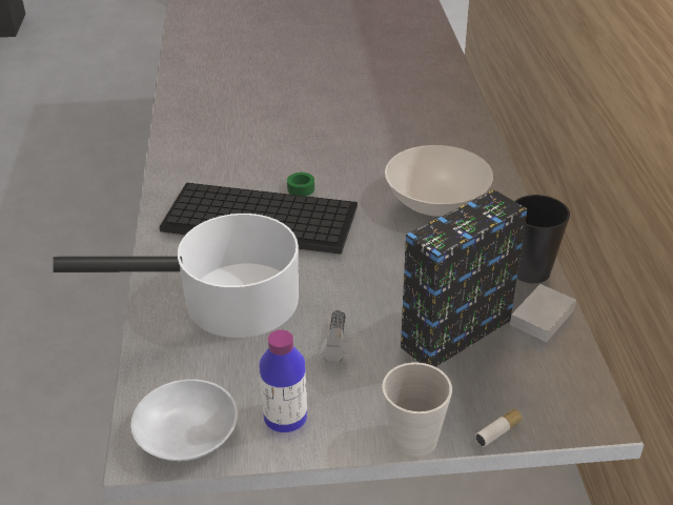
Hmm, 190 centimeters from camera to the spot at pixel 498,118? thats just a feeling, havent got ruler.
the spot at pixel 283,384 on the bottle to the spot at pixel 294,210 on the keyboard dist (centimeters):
46
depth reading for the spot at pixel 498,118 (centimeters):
234
